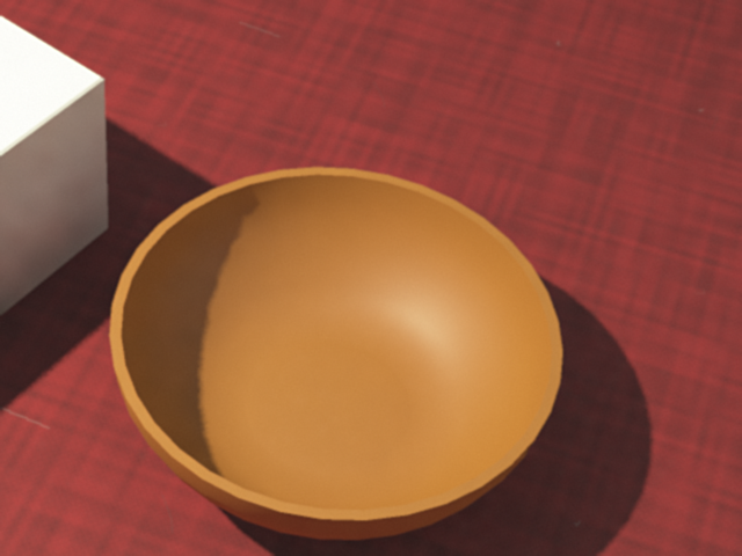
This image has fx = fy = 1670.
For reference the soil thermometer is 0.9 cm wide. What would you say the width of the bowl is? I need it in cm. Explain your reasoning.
Distance ≈ 45.5 cm
Endpoints: (110, 335), (560, 372)
Span in pixels = sqrt((560 - 110)^2 + (372 - 335)^2) = 452 px
Real span = distance * span in pixels / focal length = 45.5 * 452 / 1670 = 12.3 cm
